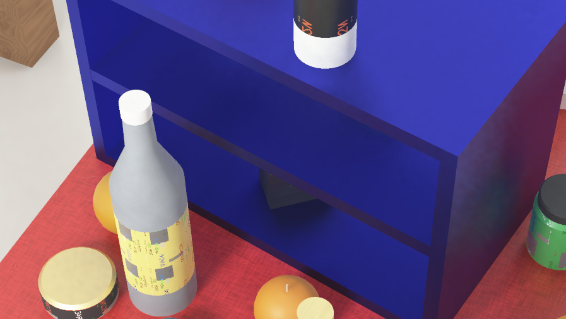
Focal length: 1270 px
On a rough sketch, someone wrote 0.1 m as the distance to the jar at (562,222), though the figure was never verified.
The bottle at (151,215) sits 1.26 m from the camera.
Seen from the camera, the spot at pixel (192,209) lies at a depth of 1.48 m.
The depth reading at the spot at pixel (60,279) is 1.38 m.
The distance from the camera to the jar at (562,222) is 1.35 m.
